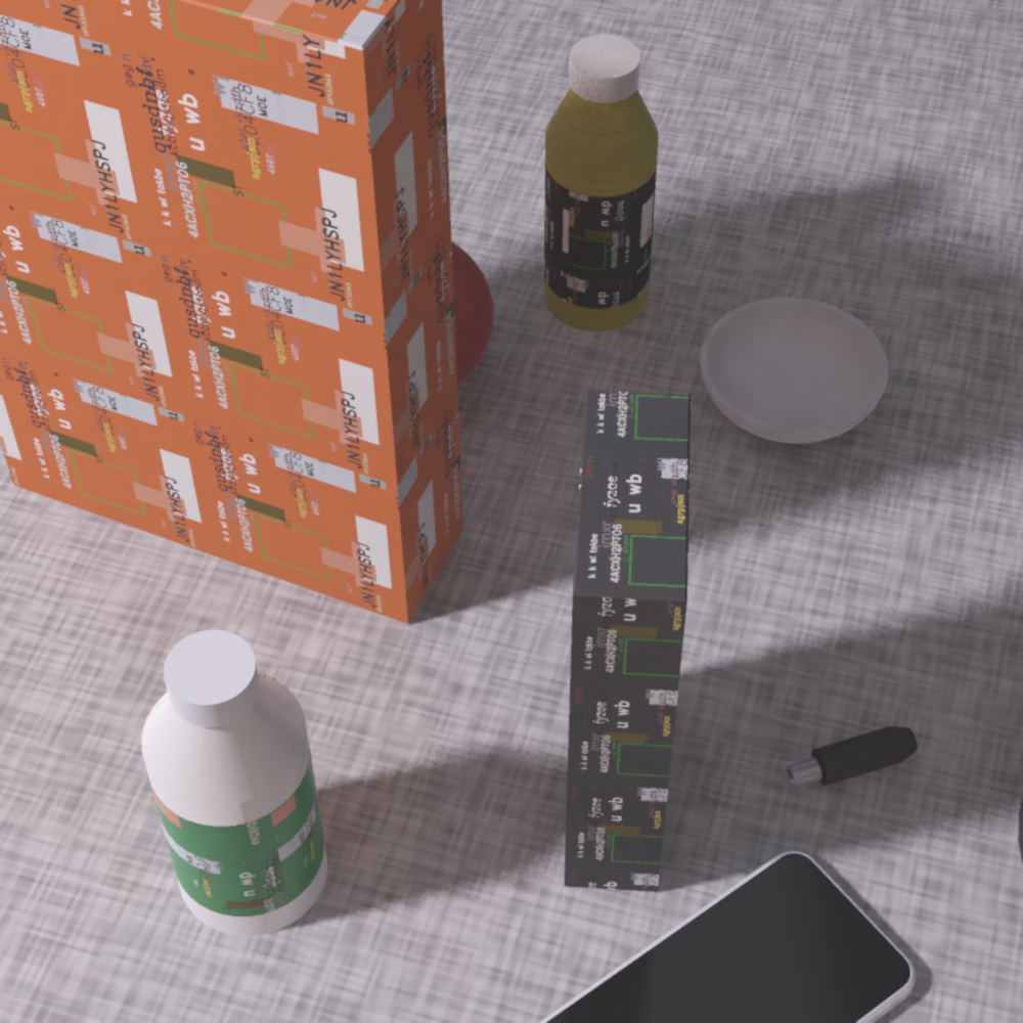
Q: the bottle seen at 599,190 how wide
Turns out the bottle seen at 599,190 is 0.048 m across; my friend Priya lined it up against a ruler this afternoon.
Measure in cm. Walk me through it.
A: Real size ~ 4.8 cm (from the question)
There's nothing to calculate: the width is 4.8 cm.
